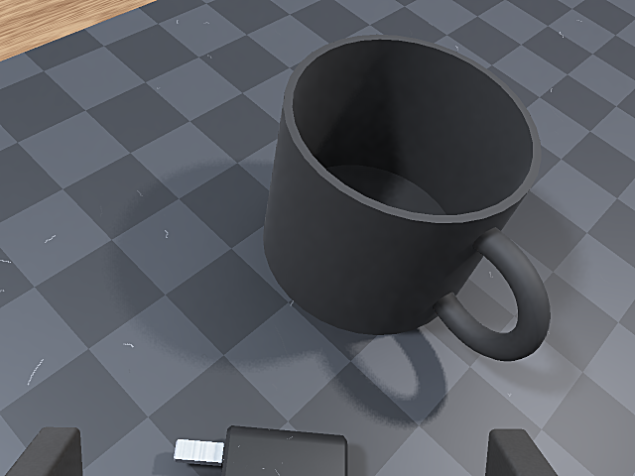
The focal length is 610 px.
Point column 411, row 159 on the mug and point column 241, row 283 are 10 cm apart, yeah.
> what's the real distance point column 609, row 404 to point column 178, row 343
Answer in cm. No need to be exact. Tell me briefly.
18 cm
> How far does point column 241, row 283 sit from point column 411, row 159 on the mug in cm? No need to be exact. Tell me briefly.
10 cm
